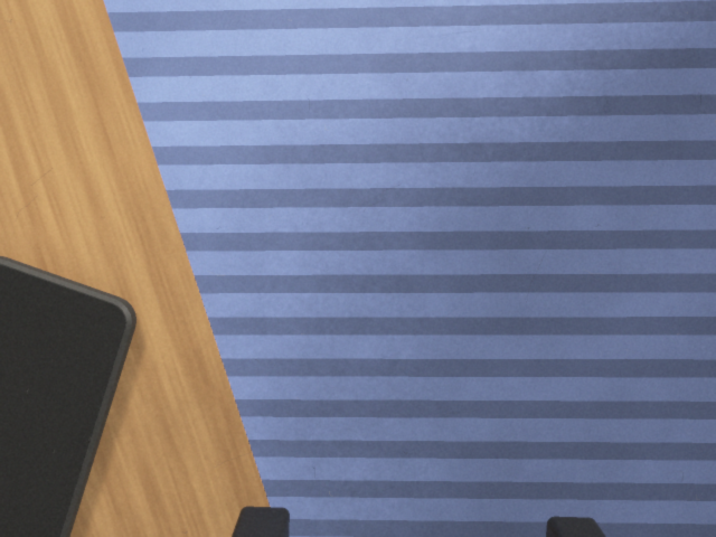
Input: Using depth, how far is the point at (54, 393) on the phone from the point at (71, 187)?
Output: 86 millimetres
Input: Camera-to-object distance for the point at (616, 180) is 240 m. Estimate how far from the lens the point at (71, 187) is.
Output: 253 millimetres
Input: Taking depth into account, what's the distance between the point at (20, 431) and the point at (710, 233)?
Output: 297 millimetres
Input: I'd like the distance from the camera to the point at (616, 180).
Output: That 240 m doesn't fit this picture. I'd estimate 245 millimetres.
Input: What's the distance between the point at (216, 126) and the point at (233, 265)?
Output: 57 millimetres
